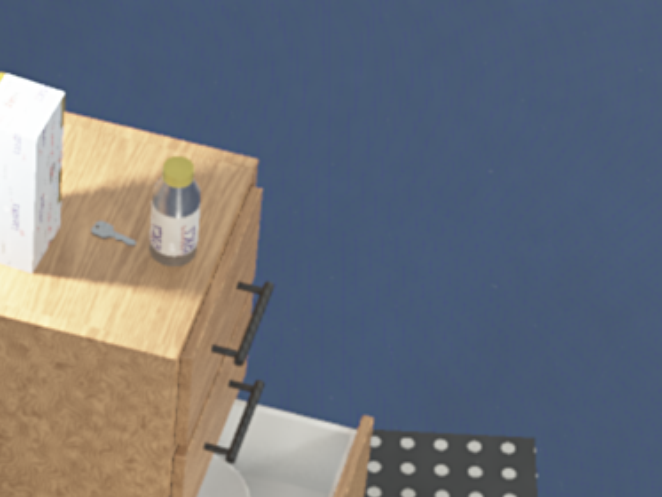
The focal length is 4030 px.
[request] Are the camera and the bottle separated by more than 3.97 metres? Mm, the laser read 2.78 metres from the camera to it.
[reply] No.
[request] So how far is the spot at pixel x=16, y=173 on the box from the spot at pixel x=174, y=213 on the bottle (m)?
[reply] Straight line: 0.12 metres.
